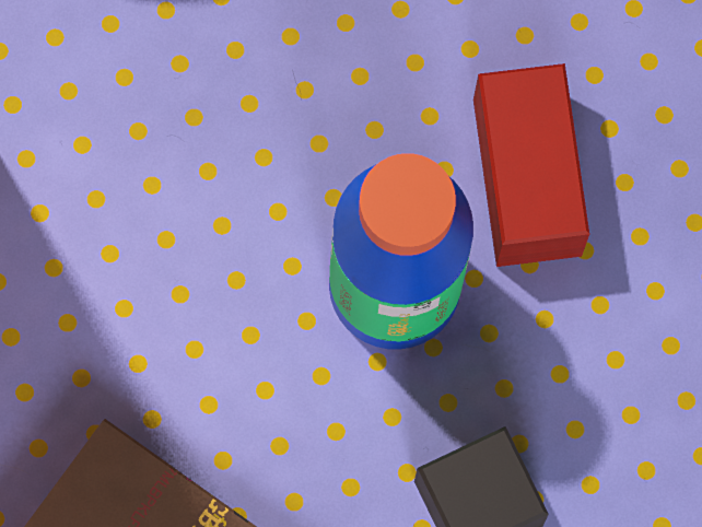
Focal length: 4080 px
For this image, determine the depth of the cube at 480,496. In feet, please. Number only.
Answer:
4
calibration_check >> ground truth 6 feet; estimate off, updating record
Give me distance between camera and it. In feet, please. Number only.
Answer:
6
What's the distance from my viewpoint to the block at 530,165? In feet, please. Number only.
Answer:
6
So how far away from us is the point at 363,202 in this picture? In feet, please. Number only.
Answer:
6
